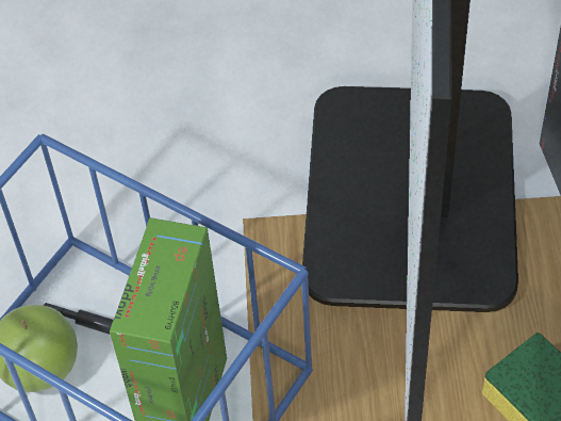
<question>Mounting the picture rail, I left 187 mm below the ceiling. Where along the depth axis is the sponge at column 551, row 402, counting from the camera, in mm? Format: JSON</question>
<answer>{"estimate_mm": 964}</answer>
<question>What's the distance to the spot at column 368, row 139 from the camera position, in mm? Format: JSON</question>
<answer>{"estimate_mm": 1135}</answer>
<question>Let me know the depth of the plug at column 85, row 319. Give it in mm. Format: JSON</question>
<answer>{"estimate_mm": 1044}</answer>
